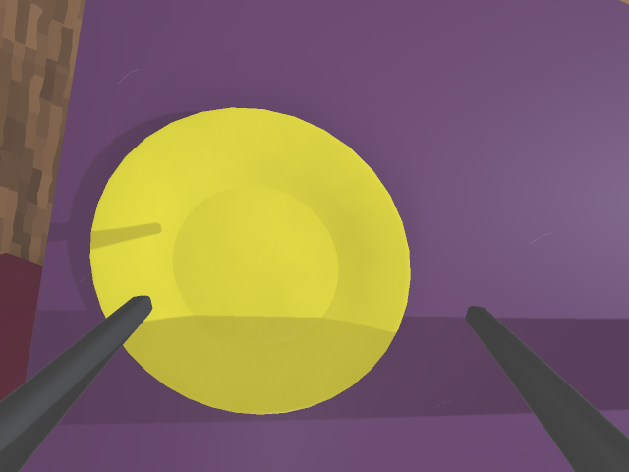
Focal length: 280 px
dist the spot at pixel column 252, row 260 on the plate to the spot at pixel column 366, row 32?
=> 17.8 centimetres
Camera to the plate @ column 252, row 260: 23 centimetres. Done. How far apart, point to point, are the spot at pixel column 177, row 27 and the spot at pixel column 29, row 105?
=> 129.9 centimetres
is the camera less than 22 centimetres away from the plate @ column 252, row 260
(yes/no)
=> no
